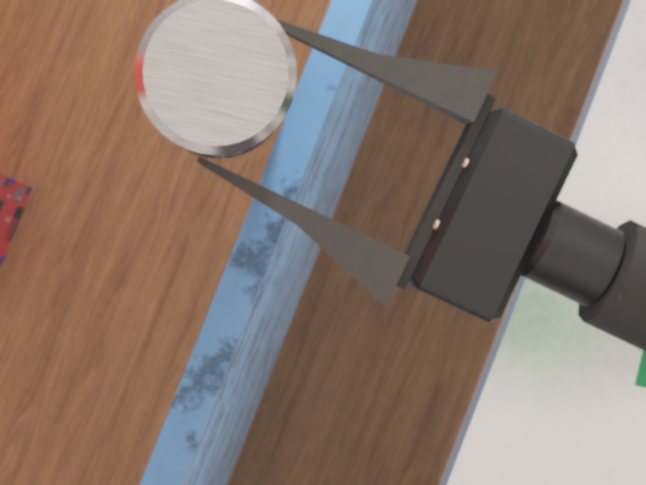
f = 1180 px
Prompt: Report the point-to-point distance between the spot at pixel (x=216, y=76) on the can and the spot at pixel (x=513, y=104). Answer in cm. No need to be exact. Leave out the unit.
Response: 112

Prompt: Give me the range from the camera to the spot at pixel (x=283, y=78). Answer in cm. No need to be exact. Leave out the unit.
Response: 54

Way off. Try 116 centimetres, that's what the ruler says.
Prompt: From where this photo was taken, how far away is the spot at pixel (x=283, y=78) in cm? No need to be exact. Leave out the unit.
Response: 116

